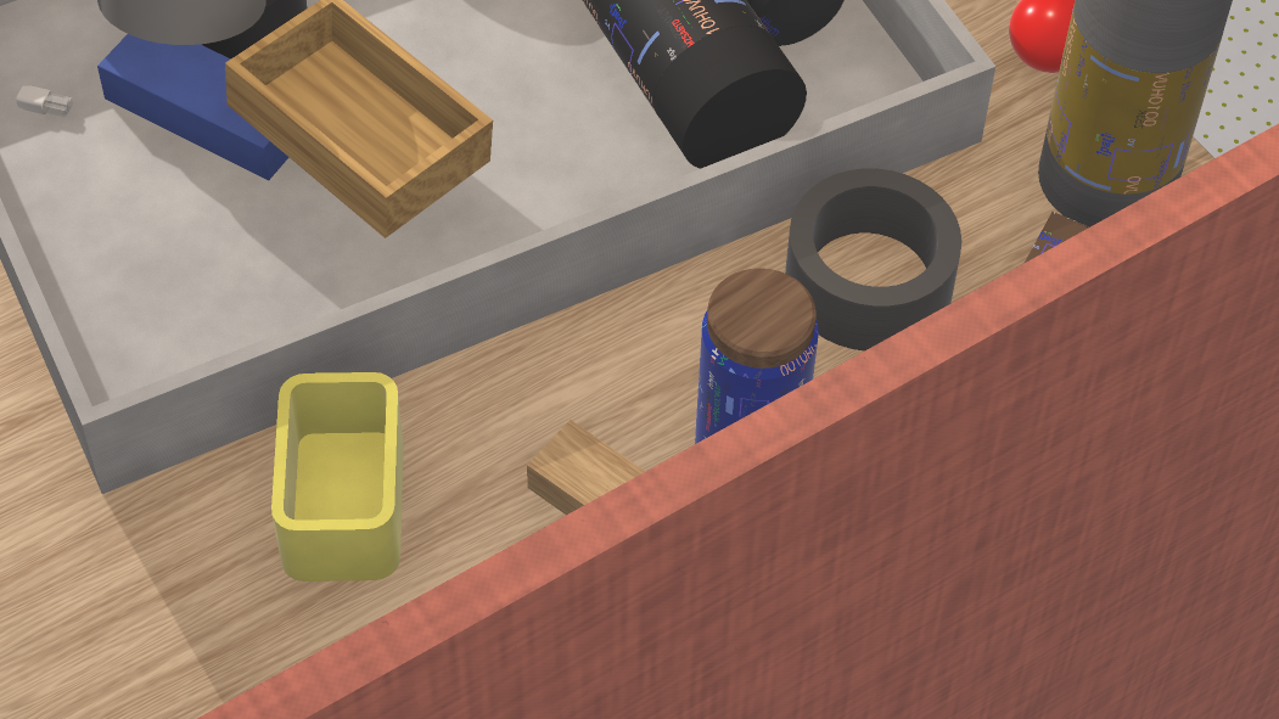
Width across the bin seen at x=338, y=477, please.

0.07 m

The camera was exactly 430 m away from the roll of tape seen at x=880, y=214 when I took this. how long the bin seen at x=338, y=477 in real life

0.12 m

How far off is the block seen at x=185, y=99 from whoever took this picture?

1.64 m

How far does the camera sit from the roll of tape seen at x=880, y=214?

It looks closer to 1.6 m, so I'd double-check that 430 m.

